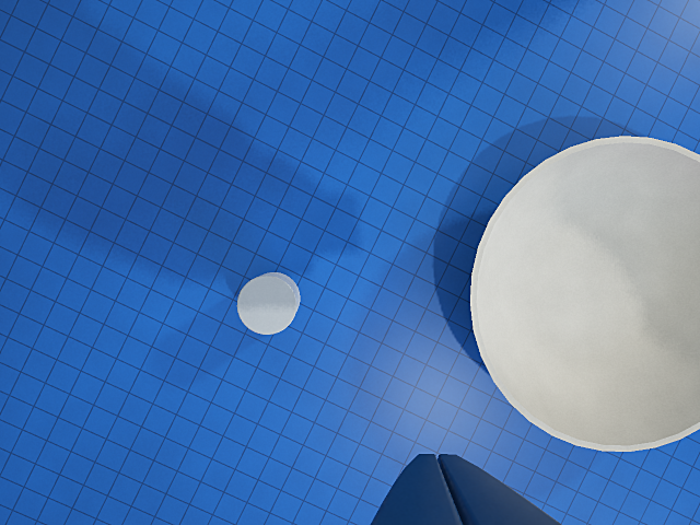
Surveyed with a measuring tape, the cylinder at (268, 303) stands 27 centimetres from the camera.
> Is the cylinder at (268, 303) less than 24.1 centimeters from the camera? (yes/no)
No.
